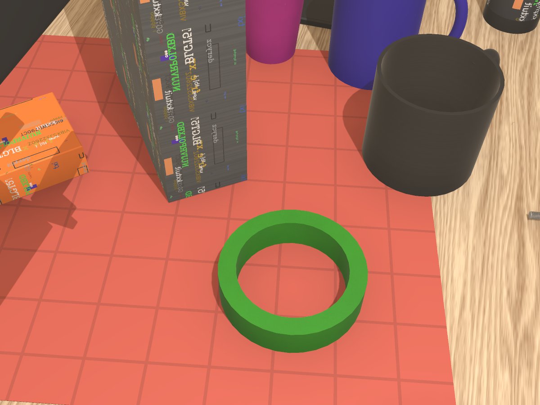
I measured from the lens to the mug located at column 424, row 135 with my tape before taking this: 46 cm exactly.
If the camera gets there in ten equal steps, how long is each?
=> 4.6 cm
